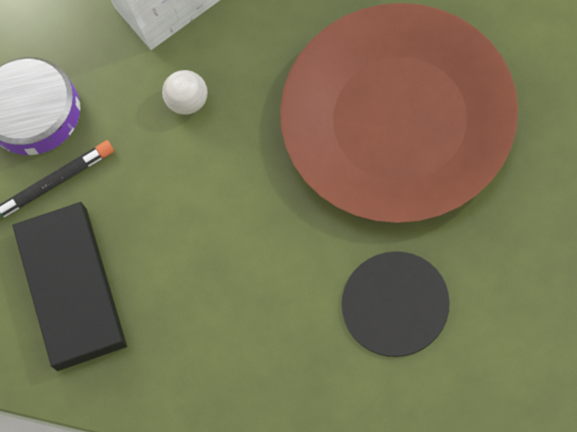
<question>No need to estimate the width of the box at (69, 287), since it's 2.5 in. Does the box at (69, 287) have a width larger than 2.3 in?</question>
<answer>Yes</answer>
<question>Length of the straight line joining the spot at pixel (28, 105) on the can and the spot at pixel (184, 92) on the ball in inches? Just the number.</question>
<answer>5.4</answer>
